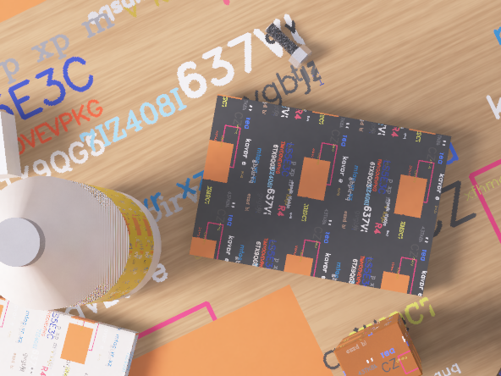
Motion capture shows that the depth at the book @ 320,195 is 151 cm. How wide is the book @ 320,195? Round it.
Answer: 14 cm wide.
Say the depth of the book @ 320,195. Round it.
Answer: 151 cm from the camera.
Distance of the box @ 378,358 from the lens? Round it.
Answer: Depth: 133 cm.
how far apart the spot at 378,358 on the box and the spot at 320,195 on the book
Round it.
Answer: I get 24 cm.
